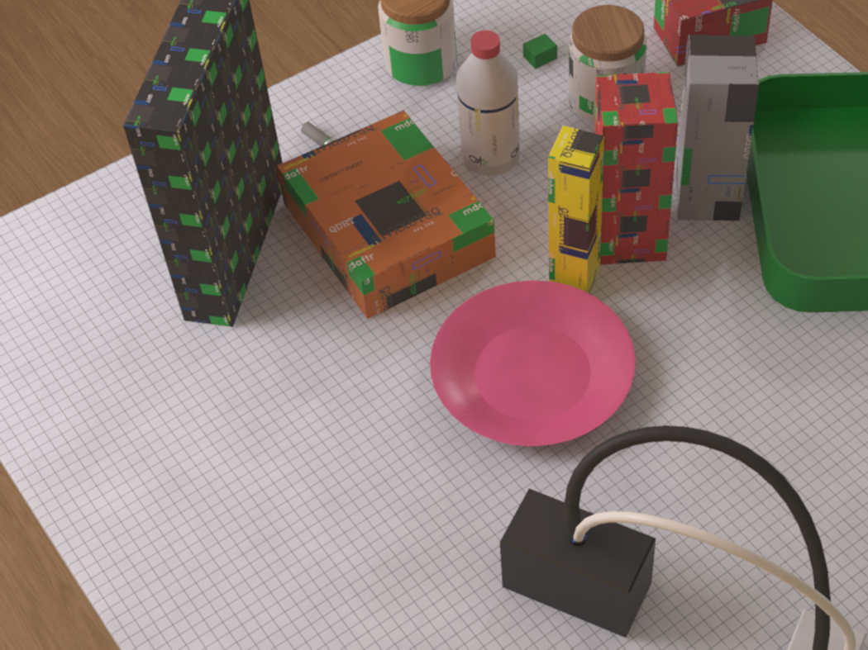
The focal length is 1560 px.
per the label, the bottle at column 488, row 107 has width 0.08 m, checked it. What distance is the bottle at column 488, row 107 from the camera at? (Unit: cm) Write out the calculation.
True span ≈ 8.0 cm (given)
Edges: (458, 103), (517, 101)
Span in the image = sqrt((517 - 458)^2 + (103 - 101)^2) = 59 px
Depth = focal length * true span / span in the image = 1560 * 8.0 / 59 = 211.5 cm
